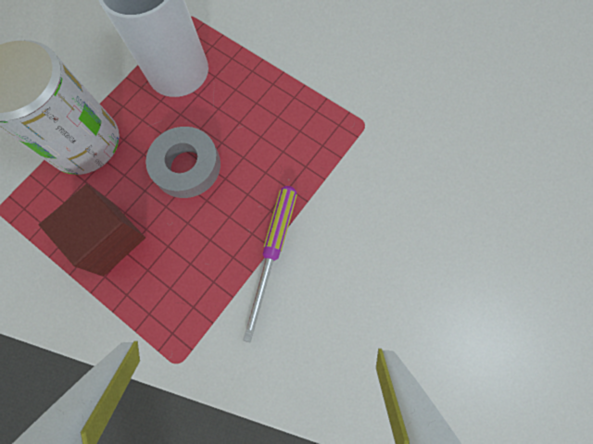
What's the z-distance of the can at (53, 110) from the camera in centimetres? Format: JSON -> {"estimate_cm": 32.6}
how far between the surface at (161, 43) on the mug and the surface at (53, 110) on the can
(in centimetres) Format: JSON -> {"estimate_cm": 10.8}
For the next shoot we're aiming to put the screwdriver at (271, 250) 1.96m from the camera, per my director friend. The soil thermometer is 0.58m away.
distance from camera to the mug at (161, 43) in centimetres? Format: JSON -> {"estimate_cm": 36.4}
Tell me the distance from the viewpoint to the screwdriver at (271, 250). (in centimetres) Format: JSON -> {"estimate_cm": 36.7}
